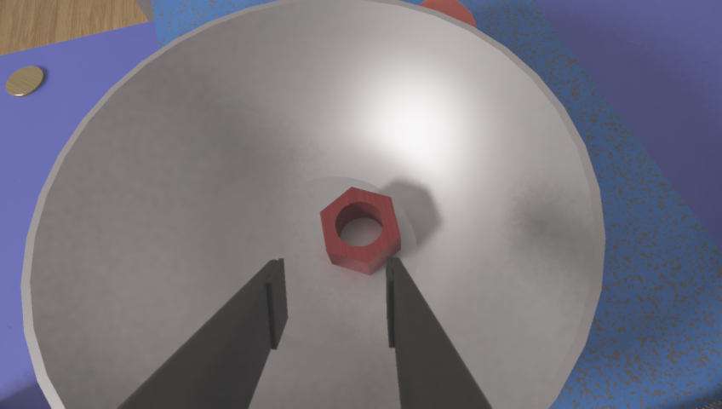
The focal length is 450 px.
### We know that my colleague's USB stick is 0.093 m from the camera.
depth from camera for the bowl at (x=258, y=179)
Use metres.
about 0.224 m

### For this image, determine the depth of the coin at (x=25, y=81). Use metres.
about 0.276 m

